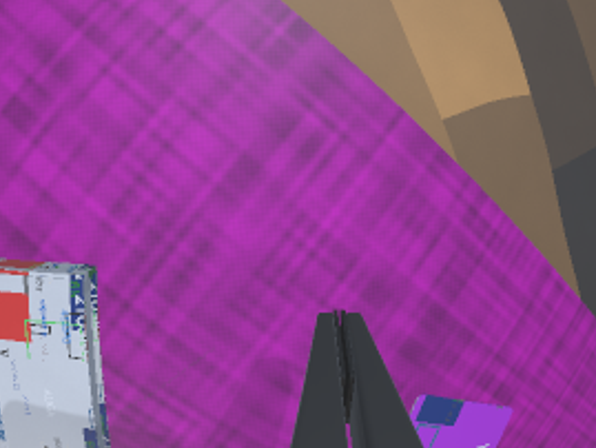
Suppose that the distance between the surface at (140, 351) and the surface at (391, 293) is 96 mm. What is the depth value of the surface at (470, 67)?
174 mm
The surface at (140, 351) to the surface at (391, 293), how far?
96 mm
